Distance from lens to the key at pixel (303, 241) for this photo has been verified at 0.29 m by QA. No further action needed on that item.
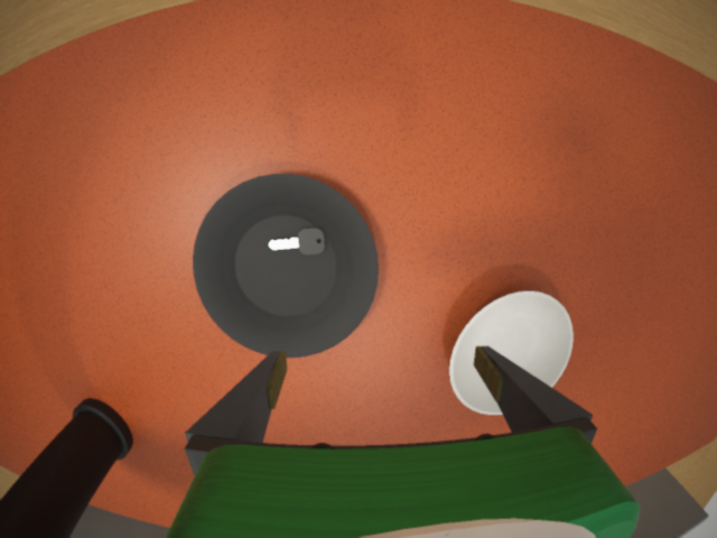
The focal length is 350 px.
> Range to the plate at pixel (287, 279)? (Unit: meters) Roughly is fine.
0.3 m
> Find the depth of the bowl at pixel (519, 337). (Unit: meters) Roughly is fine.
0.32 m
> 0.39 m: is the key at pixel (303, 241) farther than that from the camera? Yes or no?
no
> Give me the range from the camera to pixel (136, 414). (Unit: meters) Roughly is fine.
0.34 m
